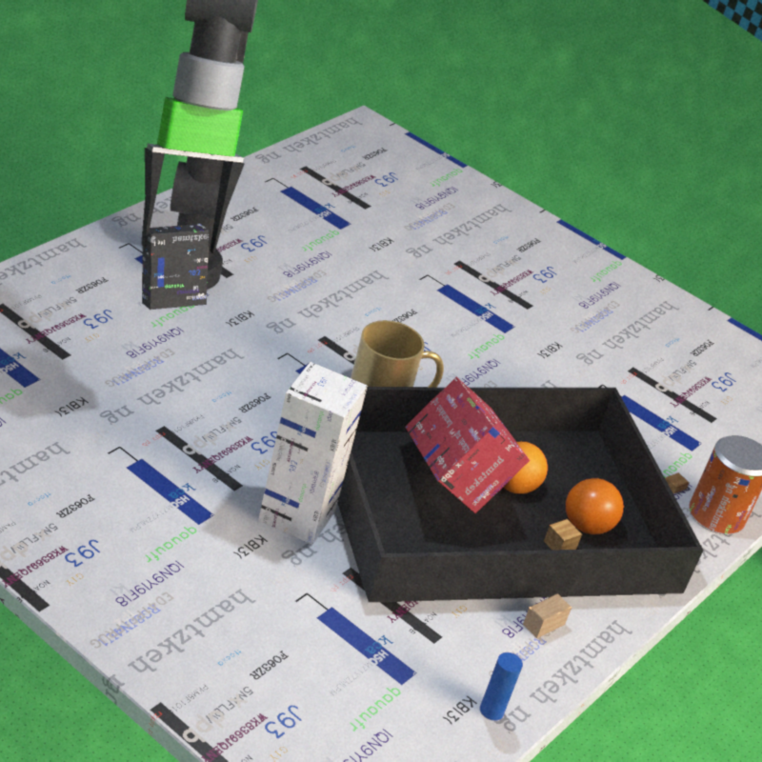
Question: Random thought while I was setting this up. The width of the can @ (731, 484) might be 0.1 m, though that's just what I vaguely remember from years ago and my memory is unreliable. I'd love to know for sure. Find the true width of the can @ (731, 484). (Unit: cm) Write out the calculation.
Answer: Depth ≈ 201.8 cm
Endpoints: (703, 471), (757, 497)
Size in the image = √((757 - 703)² + (497 - 471)²) = 60 px
Focal length ≈ 1620 px
Physical size = depth · size in the image / focal length = 201.8 · 60 / 1620 = 7.5 cm
